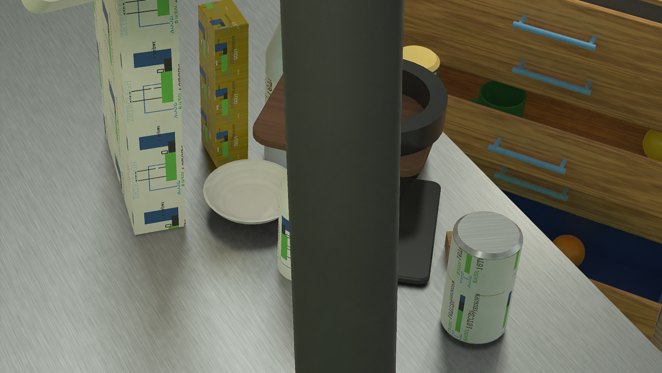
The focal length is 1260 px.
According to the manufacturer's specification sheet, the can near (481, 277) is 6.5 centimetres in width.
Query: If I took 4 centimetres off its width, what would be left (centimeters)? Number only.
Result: 2.5
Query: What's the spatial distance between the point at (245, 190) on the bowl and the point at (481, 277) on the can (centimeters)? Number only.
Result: 32.8
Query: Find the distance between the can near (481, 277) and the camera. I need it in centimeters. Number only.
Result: 117.5
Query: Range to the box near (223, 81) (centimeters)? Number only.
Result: 135.1
